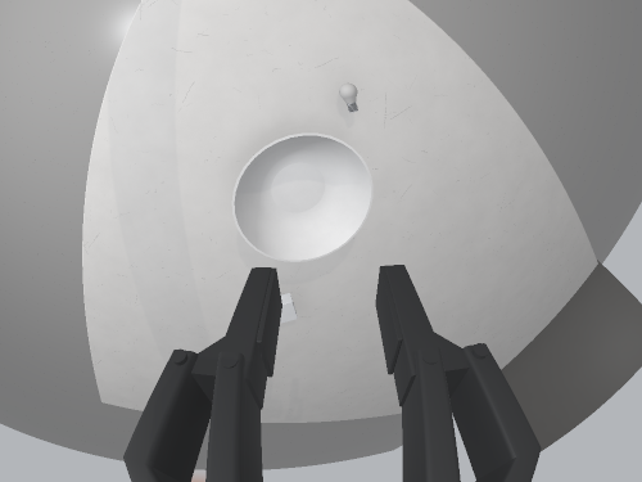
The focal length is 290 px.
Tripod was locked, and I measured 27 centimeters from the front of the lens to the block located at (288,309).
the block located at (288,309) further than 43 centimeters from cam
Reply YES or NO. NO
